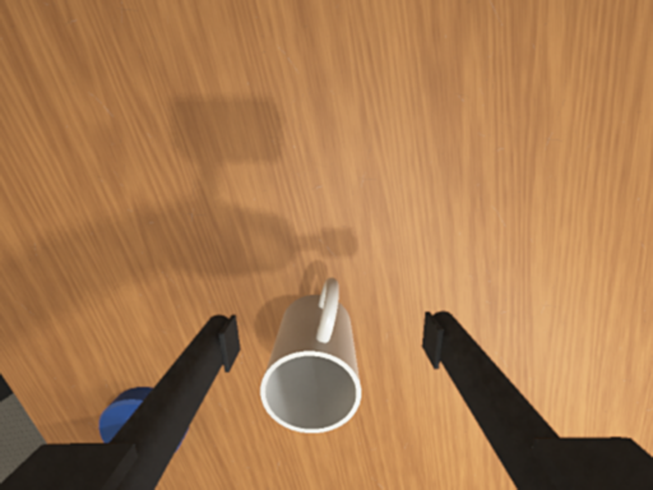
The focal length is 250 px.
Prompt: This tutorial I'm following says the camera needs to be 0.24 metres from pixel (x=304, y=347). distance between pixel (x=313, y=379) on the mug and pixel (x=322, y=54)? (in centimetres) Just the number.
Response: 27.5

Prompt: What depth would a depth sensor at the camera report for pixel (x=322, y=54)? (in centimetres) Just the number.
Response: 19.5

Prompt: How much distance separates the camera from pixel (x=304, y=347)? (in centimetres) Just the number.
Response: 17.2

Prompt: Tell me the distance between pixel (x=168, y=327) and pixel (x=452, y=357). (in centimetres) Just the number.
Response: 27.2

